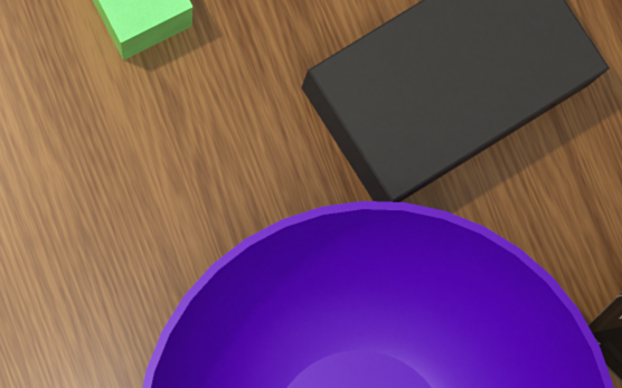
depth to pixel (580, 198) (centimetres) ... 68
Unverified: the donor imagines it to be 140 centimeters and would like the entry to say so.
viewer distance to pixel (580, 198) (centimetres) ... 68
